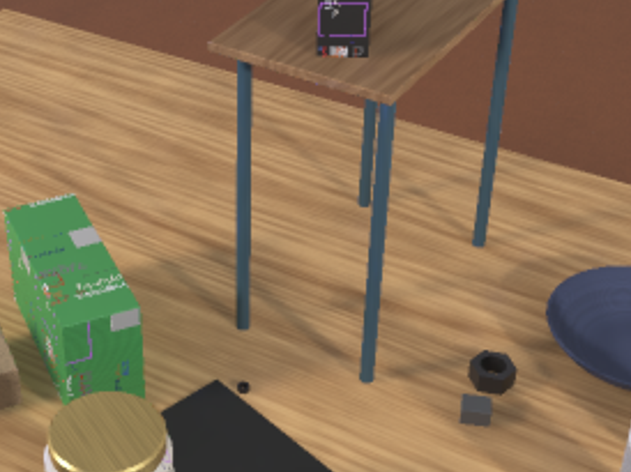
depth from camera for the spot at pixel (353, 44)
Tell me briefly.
Its depth is about 35.7 inches.
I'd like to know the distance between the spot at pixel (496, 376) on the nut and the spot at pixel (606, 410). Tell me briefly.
Just about 3.5 inches.
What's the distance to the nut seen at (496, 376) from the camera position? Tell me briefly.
Depth: 41.3 inches.
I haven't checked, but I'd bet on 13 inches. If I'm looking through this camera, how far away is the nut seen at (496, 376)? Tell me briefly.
About 41.3 inches.
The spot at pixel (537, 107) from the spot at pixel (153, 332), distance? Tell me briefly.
Estimated: 68.6 inches.
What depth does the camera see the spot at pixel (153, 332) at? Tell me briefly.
Maybe 43.2 inches.
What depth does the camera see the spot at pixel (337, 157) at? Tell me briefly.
About 52.4 inches.
